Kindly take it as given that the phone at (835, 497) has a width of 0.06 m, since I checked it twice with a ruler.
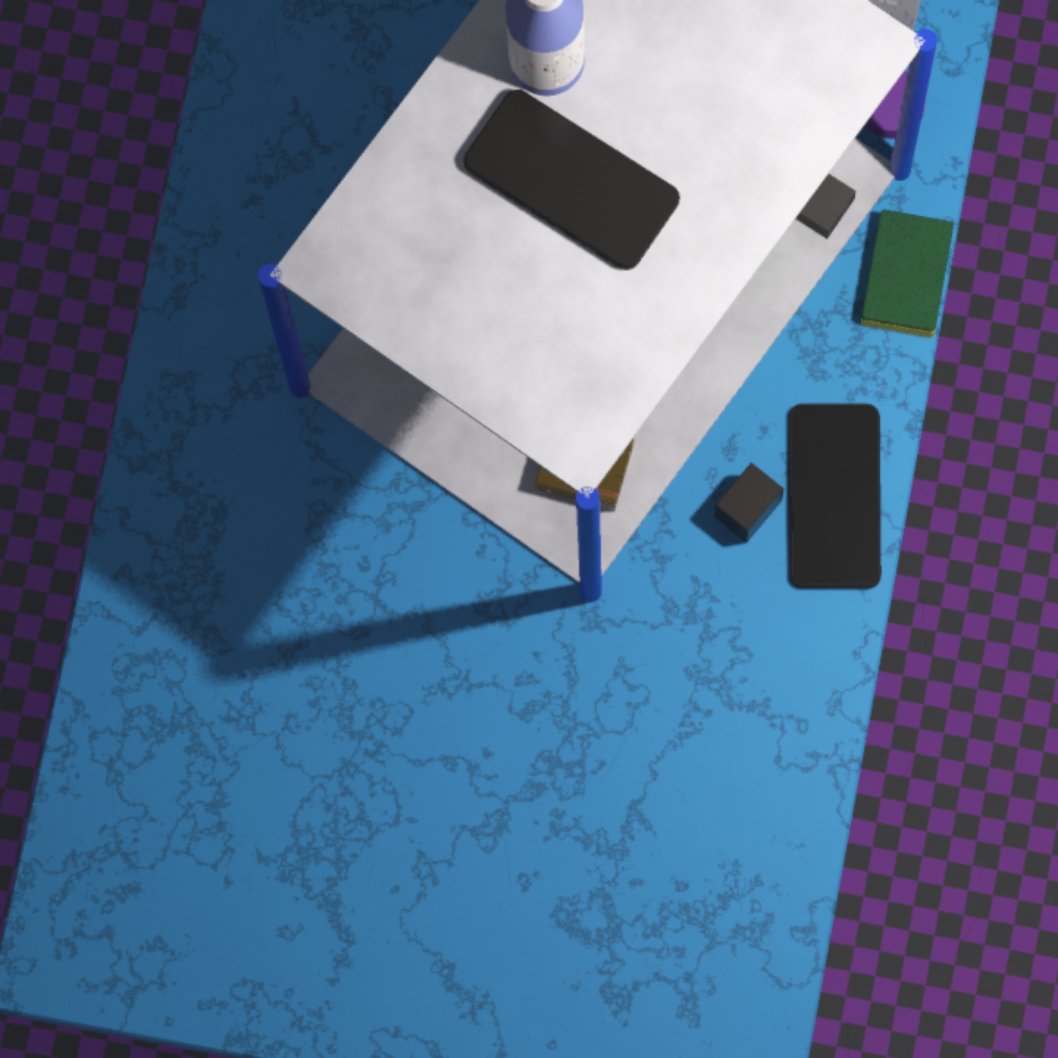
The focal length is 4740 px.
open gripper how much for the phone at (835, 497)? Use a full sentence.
The phone at (835, 497) has a width of 0.06 m.
